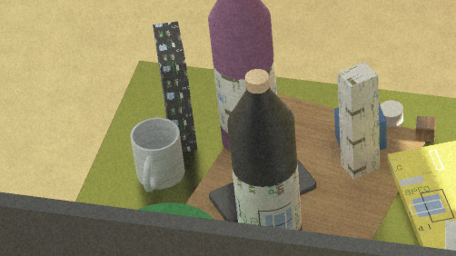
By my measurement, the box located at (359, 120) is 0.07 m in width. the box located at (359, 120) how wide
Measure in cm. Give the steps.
Real size ≈ 7.0 cm (as stated)
Answer: 7.0 cm
